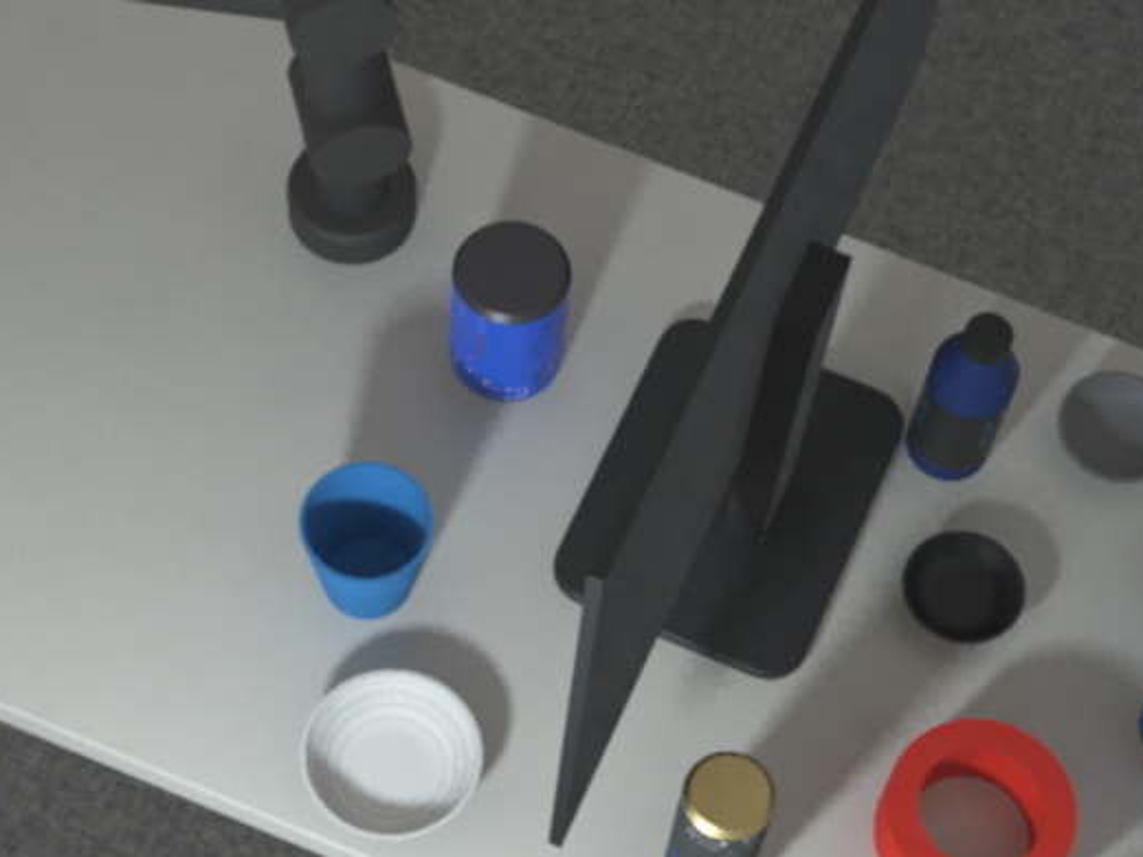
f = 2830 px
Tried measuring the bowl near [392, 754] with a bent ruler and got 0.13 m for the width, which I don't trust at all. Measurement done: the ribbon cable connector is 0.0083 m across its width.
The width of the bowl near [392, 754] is 0.11 m.
